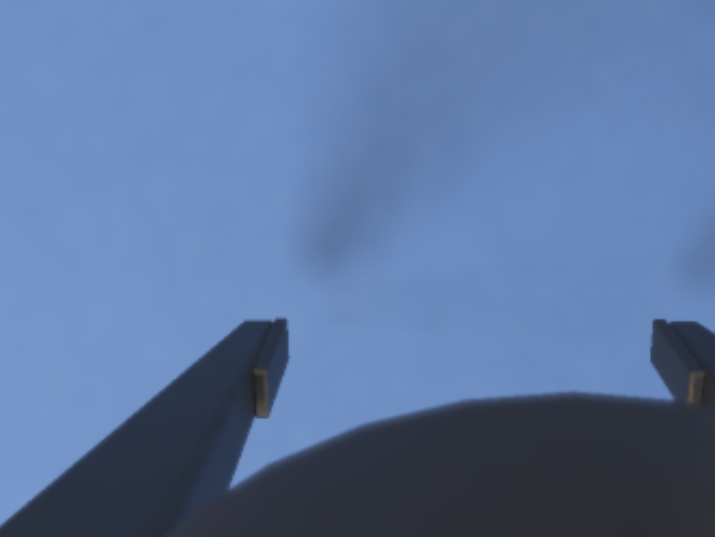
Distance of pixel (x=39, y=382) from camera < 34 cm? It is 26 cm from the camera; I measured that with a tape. Yep.
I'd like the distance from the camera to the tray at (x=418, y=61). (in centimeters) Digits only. 22.3
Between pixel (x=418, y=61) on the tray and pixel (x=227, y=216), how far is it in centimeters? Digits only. 6.6
